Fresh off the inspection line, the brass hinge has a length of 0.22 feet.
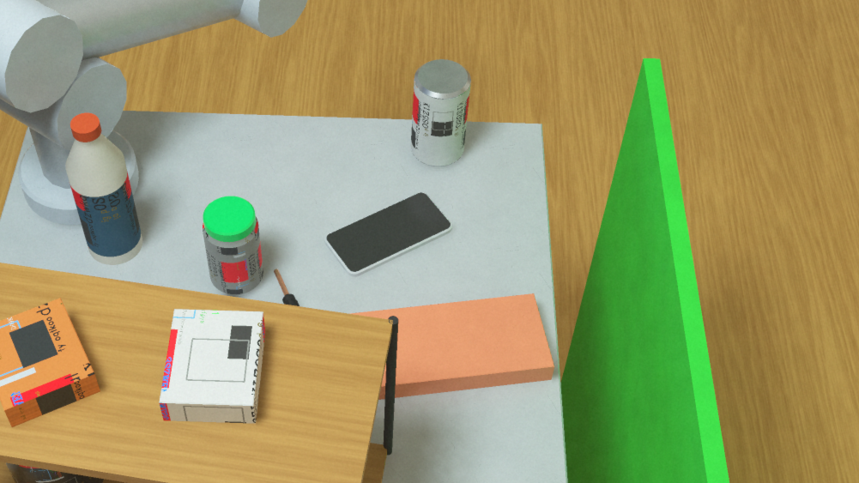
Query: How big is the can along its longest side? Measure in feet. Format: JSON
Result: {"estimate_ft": 0.4}
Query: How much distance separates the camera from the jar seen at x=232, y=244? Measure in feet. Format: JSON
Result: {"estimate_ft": 4.1}
